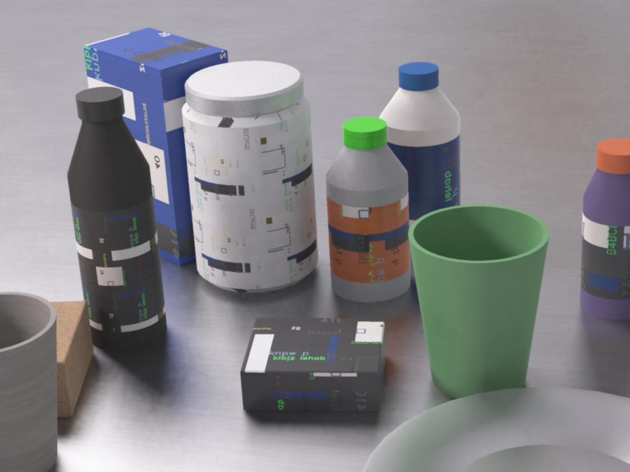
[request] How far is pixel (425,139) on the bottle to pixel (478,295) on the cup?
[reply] 24.9 centimetres
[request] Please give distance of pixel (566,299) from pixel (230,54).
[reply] 66.4 centimetres
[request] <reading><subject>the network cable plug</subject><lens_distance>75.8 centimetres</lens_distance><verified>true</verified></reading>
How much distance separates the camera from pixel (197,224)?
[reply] 98.6 centimetres
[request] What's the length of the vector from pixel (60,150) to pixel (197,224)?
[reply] 32.9 centimetres
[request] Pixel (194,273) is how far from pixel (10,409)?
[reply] 28.4 centimetres
